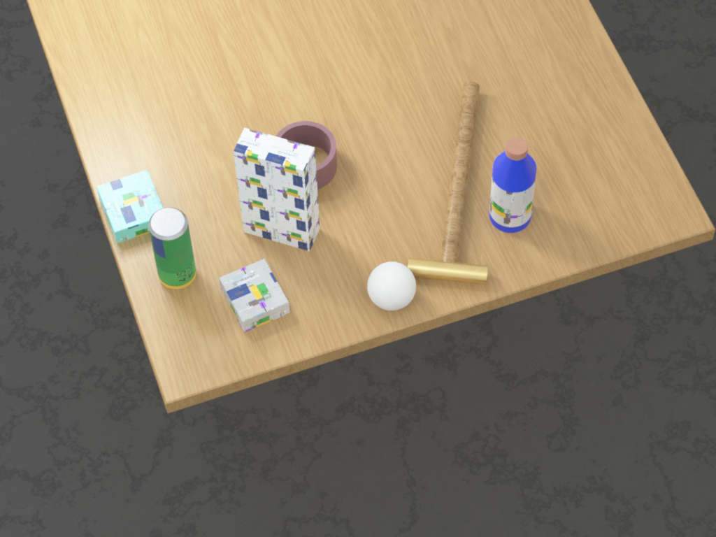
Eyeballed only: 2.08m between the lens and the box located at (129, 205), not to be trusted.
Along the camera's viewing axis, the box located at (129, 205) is 2.64m out.
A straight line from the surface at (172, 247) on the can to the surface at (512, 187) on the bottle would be 0.47m long.
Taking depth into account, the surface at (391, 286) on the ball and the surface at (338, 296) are 0.1m apart.
